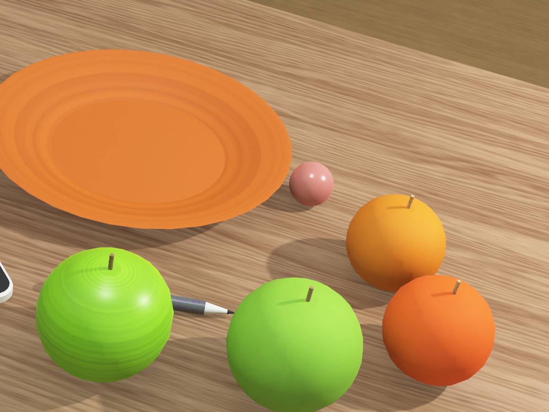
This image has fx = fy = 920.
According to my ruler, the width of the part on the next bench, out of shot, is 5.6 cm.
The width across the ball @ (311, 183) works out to 3.3 cm.
